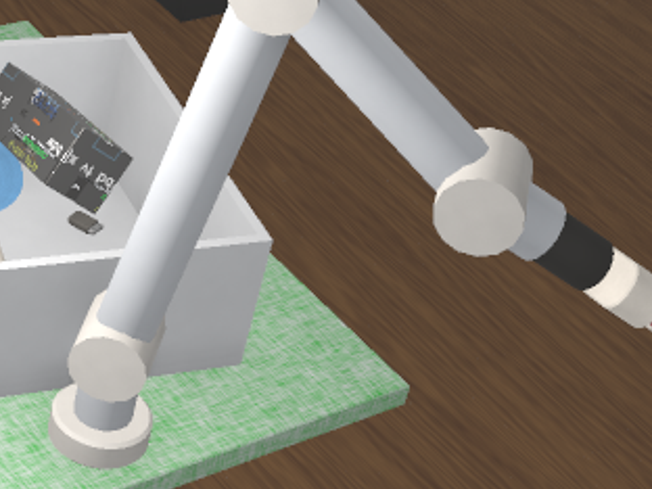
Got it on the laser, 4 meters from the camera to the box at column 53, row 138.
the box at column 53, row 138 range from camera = 4 meters
